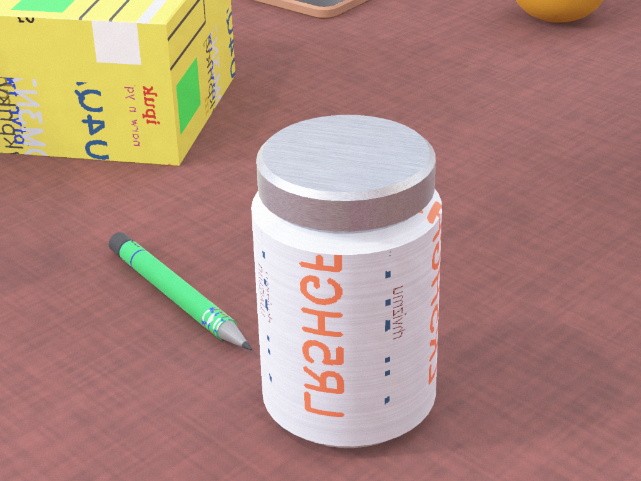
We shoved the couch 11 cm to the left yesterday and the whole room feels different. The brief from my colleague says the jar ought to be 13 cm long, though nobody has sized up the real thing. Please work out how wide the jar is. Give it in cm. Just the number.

6.2

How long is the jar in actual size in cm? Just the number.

11.5

